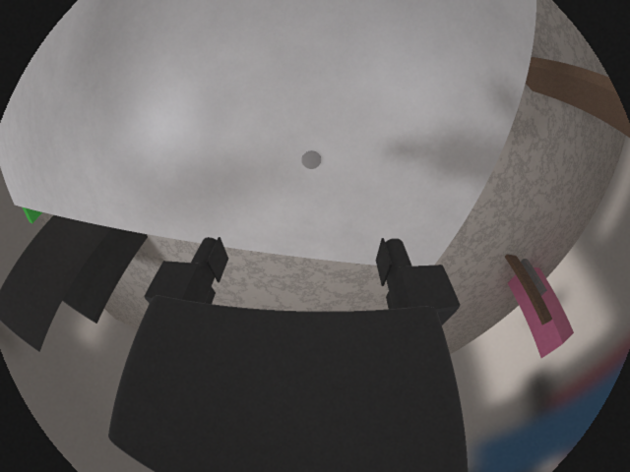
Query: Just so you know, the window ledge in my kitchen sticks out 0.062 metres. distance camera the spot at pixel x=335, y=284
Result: 1.744 metres.
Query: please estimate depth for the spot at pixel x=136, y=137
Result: 0.184 metres.
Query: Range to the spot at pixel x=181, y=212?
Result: 0.27 metres.
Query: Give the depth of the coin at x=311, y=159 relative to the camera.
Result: 0.222 metres.
